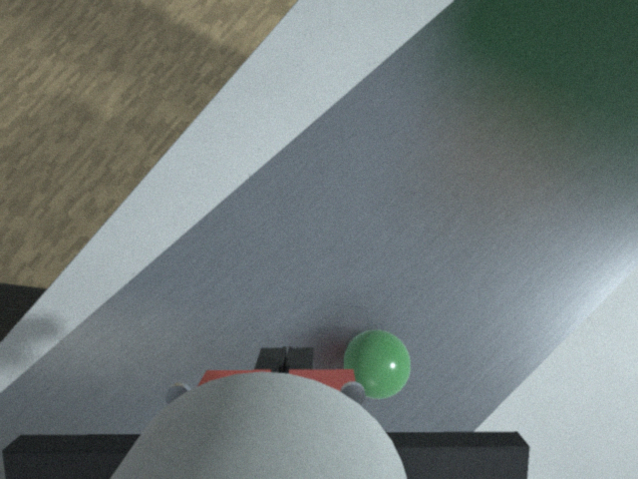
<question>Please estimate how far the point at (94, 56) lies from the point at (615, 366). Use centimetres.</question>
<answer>151.1 cm</answer>
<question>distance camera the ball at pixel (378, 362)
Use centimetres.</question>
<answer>22.4 cm</answer>
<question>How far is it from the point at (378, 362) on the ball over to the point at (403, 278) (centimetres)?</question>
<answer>6.8 cm</answer>
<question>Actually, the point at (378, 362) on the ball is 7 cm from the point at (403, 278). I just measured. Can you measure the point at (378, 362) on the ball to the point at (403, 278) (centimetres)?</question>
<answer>7 cm</answer>
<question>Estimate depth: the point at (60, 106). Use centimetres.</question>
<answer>127.8 cm</answer>
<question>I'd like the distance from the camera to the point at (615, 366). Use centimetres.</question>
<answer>25.8 cm</answer>
